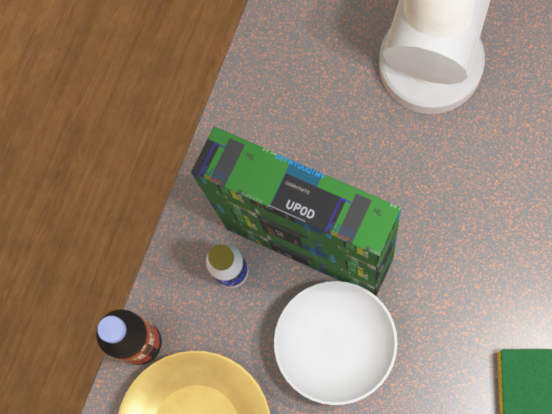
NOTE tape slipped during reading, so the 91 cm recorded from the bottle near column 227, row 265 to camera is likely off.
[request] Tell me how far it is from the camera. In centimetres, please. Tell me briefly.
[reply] The bottle near column 227, row 265 has a depth from the camera of 125.8 cm.
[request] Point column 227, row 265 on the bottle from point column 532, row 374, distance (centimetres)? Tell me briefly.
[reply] From point column 227, row 265 on the bottle to point column 532, row 374 it is 39.4 cm.
